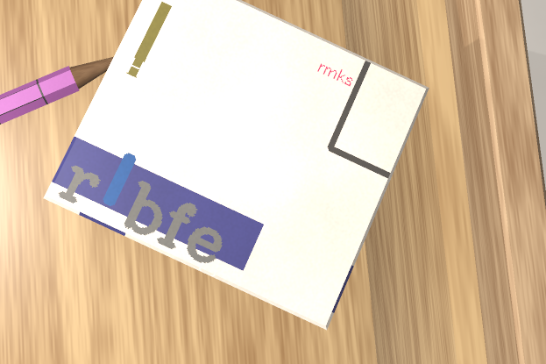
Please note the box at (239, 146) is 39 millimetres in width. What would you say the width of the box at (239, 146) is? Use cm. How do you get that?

True size ≈ 3.9 cm (as stated)
Answer: 3.9 cm
